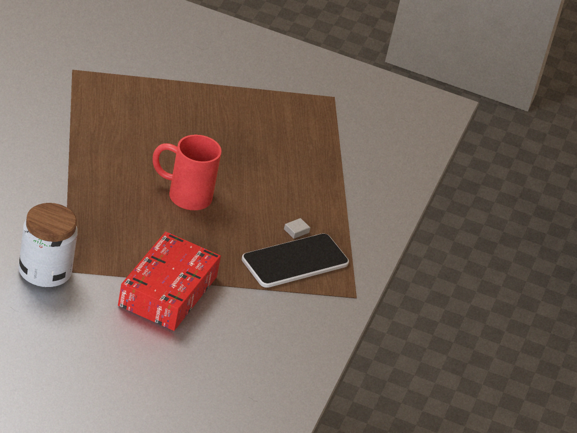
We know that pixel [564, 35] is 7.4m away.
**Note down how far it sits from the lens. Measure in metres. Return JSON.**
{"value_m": 7.4}

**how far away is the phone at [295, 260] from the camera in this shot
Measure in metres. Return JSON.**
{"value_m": 4.44}

